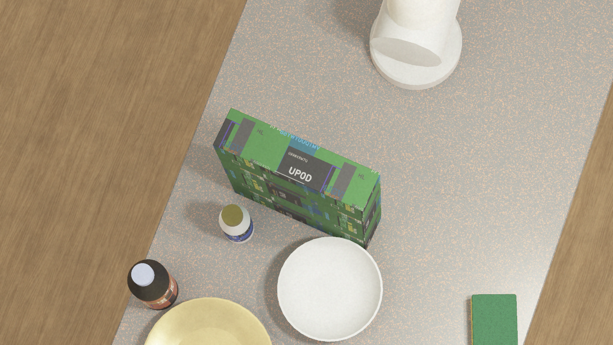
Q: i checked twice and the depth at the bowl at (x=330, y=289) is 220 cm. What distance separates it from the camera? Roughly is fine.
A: 220 cm
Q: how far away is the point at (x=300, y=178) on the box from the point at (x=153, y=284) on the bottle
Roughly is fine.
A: Approx. 29 cm
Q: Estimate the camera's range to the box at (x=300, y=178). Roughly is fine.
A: Approx. 194 cm
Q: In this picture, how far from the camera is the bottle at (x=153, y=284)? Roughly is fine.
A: Approx. 208 cm
